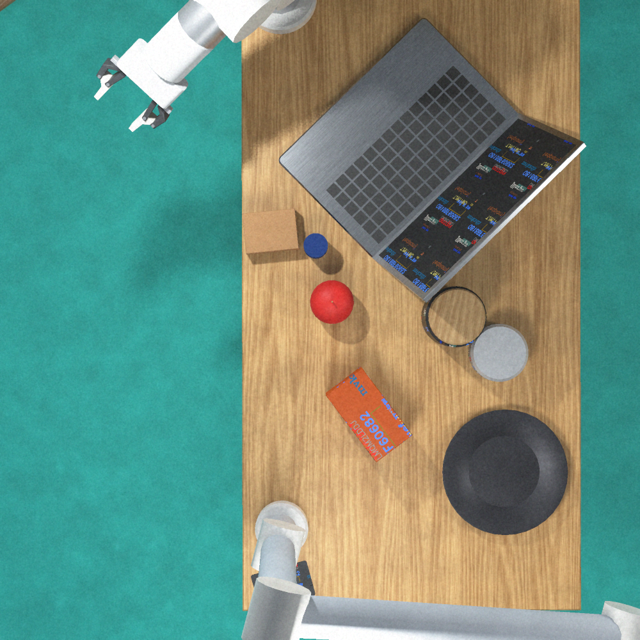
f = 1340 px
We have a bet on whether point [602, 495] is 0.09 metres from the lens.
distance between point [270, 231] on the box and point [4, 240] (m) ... 1.05
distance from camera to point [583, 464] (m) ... 2.84
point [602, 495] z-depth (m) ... 2.84
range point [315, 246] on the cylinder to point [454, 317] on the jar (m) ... 0.23
